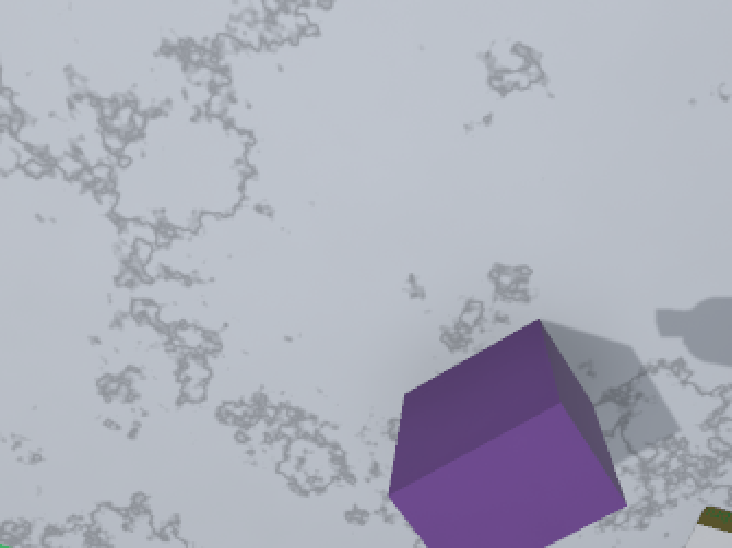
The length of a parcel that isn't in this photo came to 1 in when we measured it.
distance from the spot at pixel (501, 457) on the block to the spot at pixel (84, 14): 9 in.
